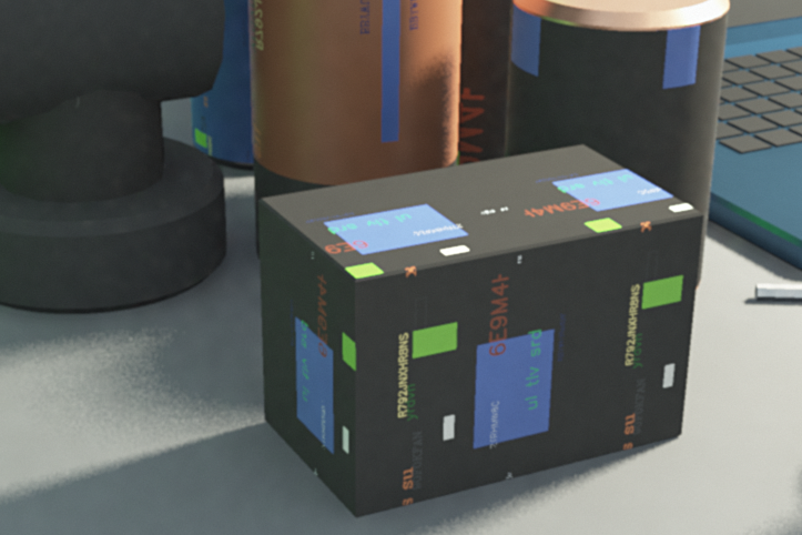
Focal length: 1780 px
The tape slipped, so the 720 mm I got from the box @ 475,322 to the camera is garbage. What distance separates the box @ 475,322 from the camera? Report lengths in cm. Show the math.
Physical size: about 13.2 cm
Edges: (263, 365), (694, 293)
Size in pixels = sqrt((694 - 263)^2 + (365 - 293)^2) = 437 px
Distance = focal length * physical size / size in pixels = 1780 * 13.2 / 437 = 53.8 cm
